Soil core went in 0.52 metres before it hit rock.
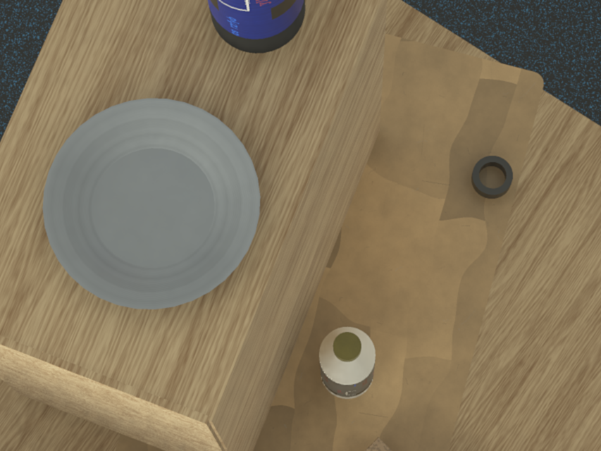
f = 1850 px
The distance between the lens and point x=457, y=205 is 2.2 metres.
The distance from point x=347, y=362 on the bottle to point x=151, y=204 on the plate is 0.4 metres.
